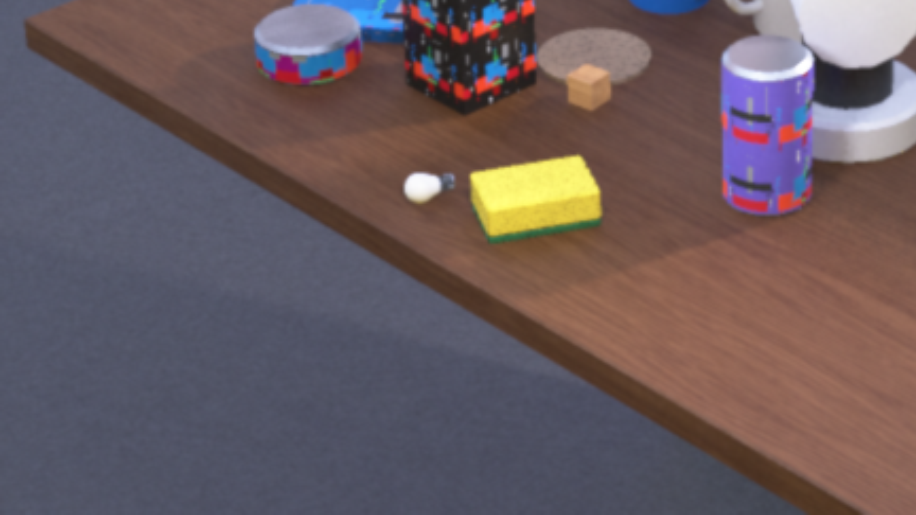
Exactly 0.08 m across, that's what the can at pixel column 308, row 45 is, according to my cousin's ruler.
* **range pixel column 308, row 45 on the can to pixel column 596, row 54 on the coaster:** 0.23 m
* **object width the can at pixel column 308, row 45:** 0.08 m
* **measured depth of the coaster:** 2.29 m
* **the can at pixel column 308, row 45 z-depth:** 2.25 m
